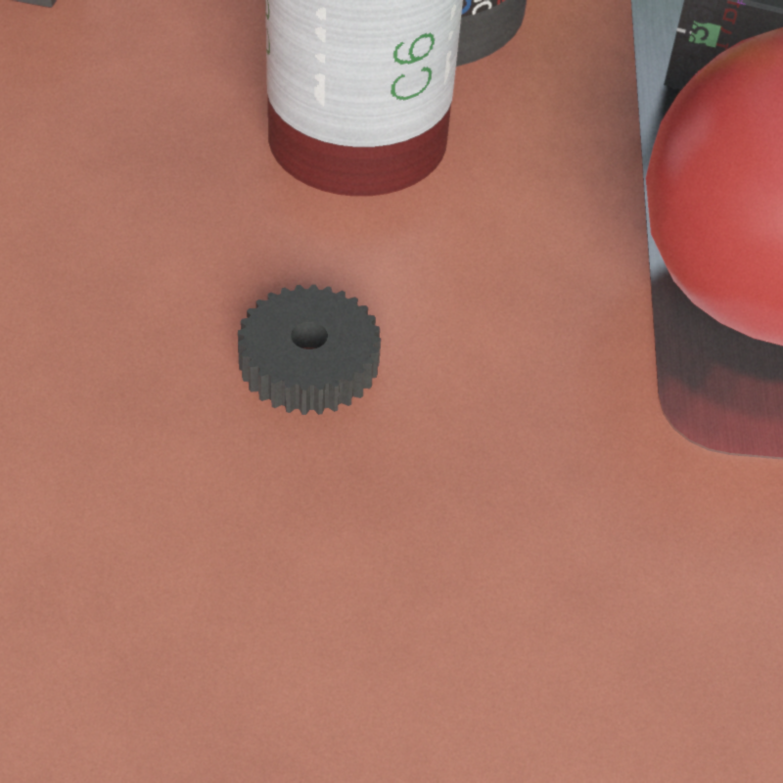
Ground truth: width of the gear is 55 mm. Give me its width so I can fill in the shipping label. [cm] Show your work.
Real size = 5.5 cm (your figure)
So the width is 5.5 cm.
